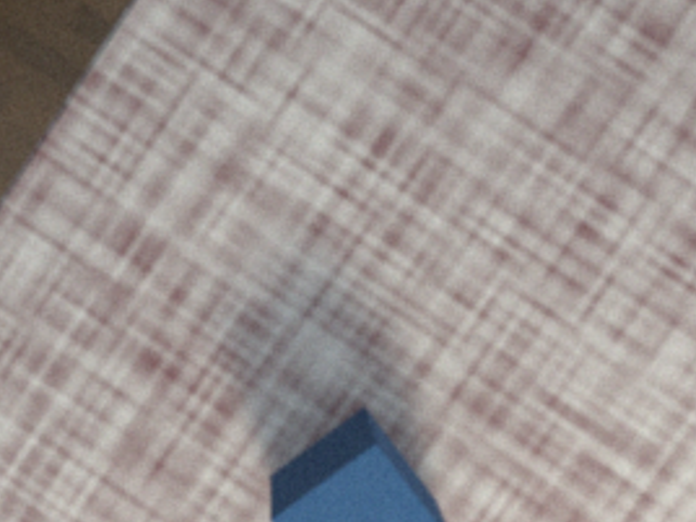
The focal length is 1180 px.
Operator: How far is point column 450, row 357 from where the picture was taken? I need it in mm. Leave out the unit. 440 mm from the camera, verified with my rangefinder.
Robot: 440
